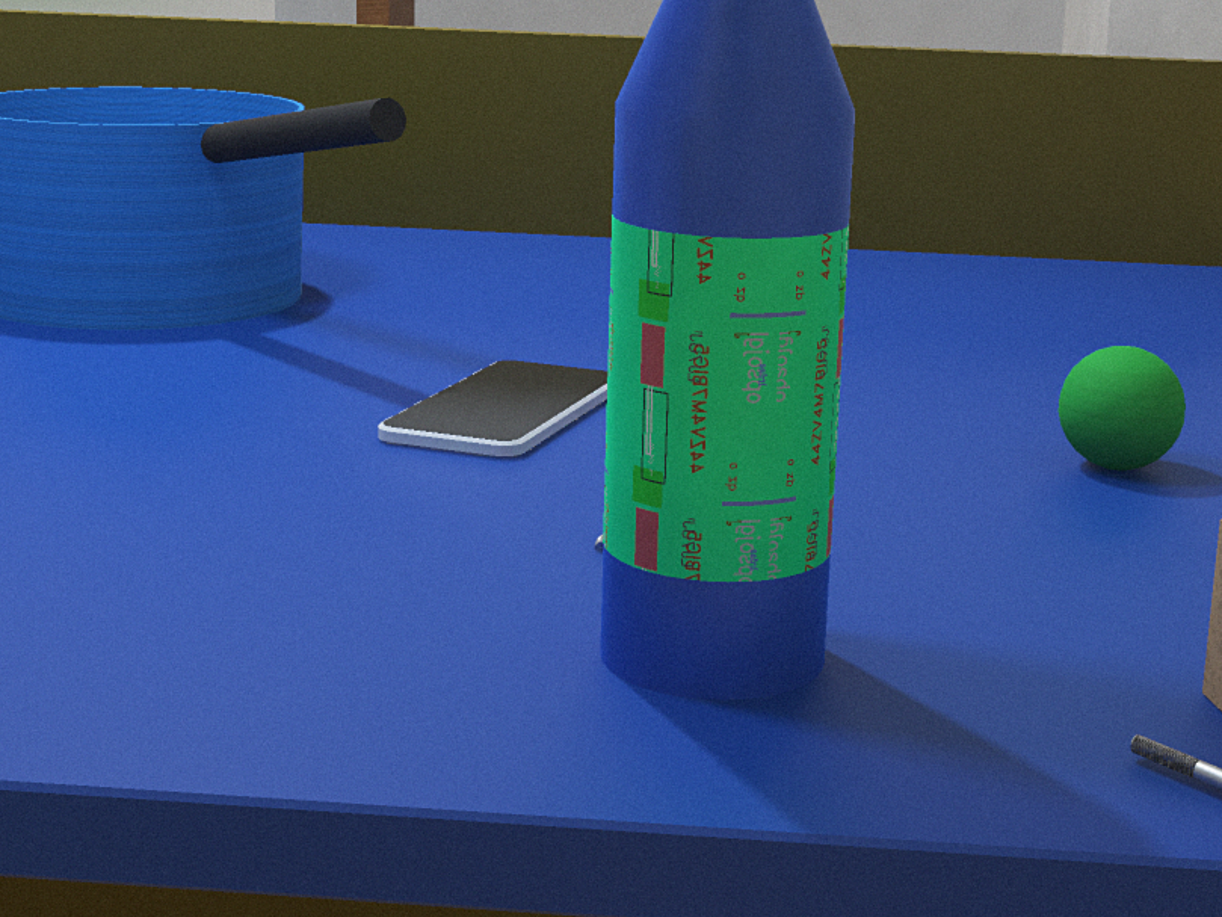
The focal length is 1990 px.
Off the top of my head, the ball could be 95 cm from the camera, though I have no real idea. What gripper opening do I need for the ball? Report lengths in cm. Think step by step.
Depth ≈ 89.3 cm
Edges: (1059, 407), (1184, 407)
Size in pixels = 1184 - 1059 = 125 px
Actual size = depth × size in pixels / focal length = 89.3 × 125 / 1990 = 5.6 cm
